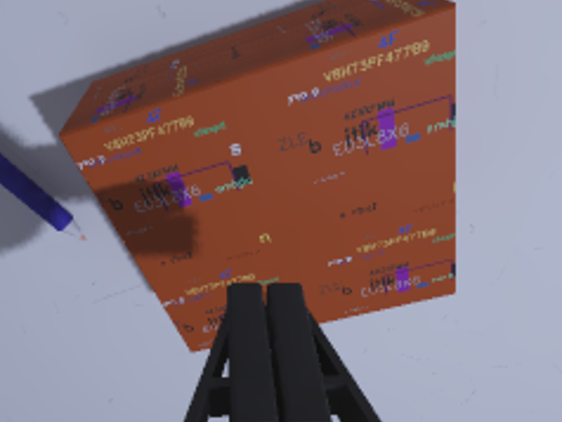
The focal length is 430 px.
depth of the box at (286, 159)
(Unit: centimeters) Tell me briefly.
Maybe 13.3 cm.
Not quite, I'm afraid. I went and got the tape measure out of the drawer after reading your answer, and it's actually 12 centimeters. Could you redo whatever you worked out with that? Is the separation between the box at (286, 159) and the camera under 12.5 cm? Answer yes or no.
yes
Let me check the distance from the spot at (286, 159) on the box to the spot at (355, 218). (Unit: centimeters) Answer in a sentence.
I get 3.1 cm.
